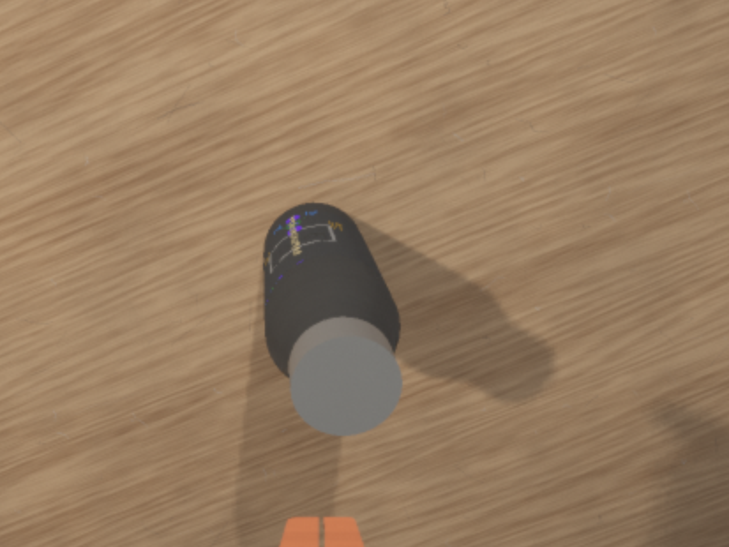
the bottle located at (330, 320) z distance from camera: 0.192 m.
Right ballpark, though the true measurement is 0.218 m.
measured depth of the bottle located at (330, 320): 0.218 m.
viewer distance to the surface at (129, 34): 0.297 m.
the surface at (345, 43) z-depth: 0.312 m.
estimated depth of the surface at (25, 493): 0.362 m.
